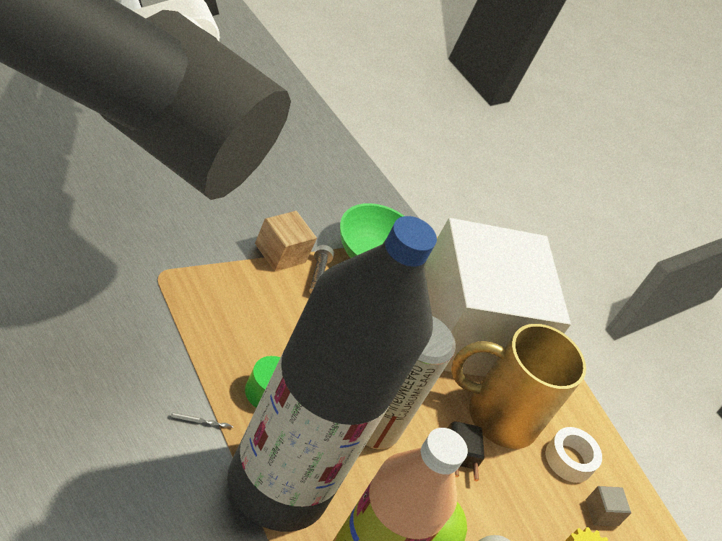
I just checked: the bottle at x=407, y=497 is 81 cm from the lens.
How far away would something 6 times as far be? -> 486 cm
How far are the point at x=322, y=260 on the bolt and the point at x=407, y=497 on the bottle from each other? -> 36.8 cm
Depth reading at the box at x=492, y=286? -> 106.3 cm
